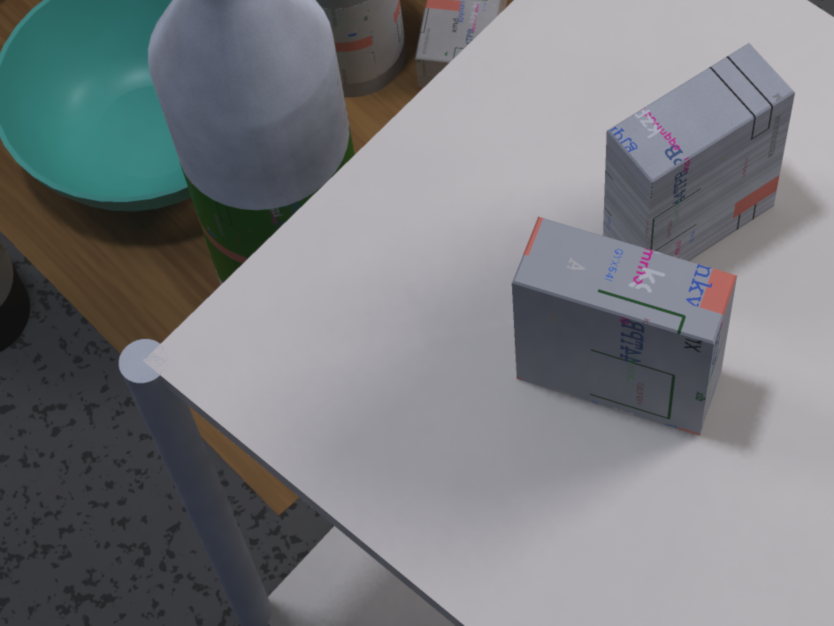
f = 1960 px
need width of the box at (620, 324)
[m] 0.078 m
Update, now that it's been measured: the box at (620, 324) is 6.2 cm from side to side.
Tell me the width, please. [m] 0.062 m
